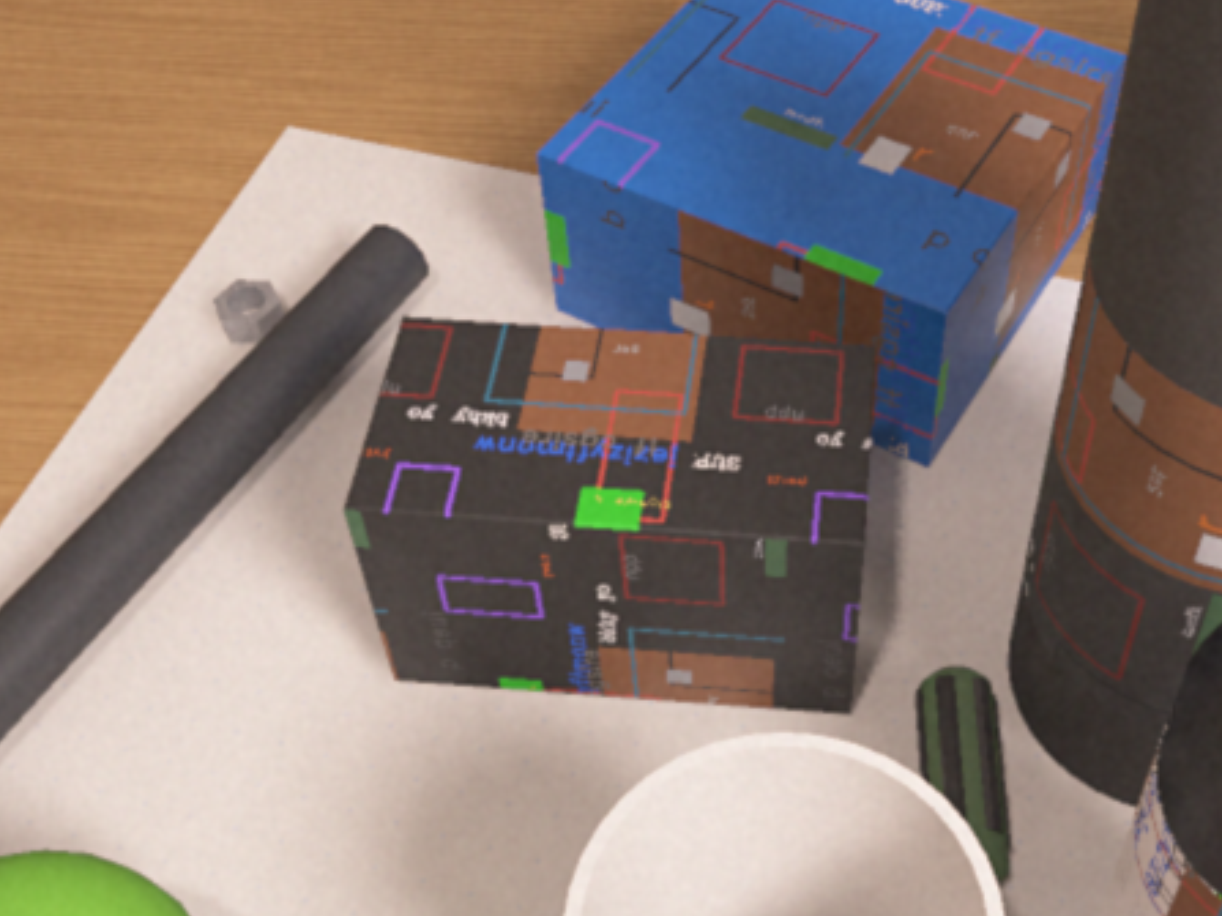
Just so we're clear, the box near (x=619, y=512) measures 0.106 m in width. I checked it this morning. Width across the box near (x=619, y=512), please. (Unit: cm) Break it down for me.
Actual span = 10.6 cm (as stated)
No estimate is needed, so the answer is 10.6 cm.
